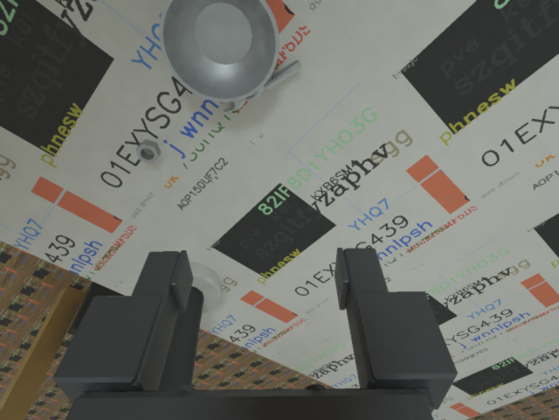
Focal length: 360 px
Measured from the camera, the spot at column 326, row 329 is 56.1 centimetres away.
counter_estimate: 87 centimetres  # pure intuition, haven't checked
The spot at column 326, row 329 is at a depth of 56.1 centimetres.
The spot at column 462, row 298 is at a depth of 52.7 centimetres.
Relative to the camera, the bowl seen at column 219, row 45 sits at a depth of 29.4 centimetres.
